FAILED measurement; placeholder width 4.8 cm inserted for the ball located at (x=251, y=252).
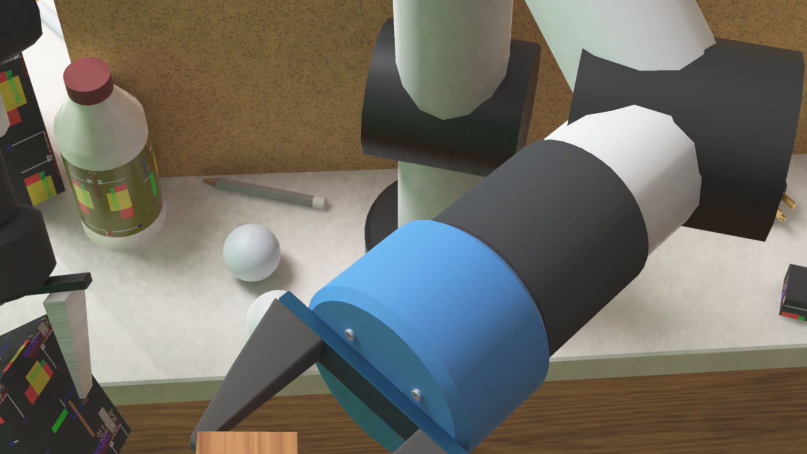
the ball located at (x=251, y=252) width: 3.9 cm
